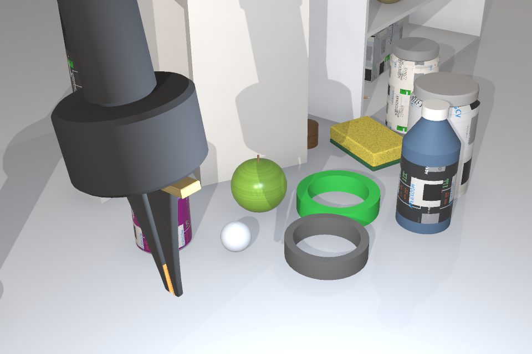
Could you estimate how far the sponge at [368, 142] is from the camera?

97.2cm

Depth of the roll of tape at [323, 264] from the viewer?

74.6cm

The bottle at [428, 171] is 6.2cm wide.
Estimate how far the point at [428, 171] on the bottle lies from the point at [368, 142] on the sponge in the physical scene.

19.2cm

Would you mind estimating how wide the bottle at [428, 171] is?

6.2cm

